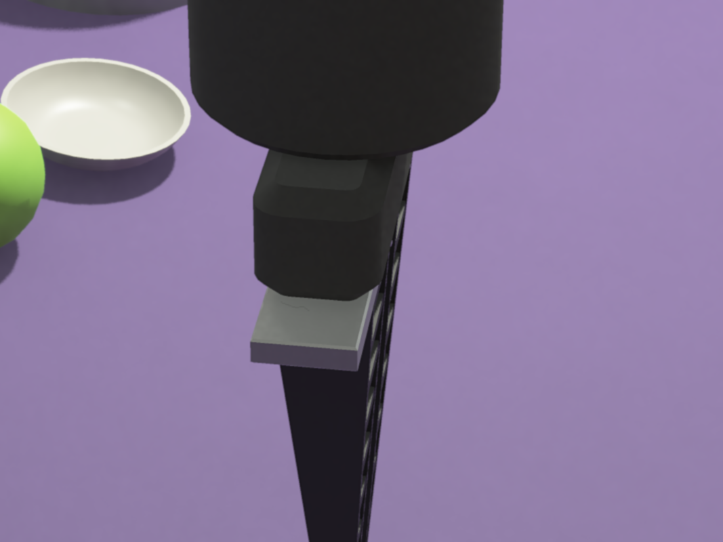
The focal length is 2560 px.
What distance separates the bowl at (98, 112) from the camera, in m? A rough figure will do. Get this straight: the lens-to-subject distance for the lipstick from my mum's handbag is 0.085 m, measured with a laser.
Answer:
1.38
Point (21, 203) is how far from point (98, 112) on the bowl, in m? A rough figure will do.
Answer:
0.16
